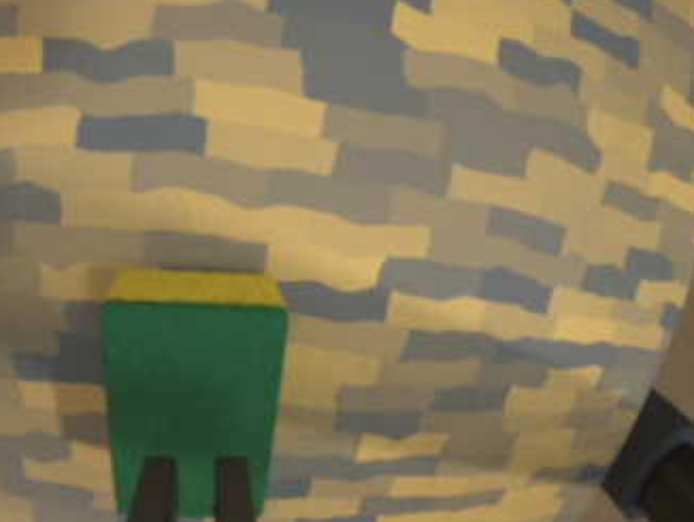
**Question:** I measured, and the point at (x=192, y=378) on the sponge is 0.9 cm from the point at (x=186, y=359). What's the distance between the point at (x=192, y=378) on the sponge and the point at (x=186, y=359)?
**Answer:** 0.9 cm

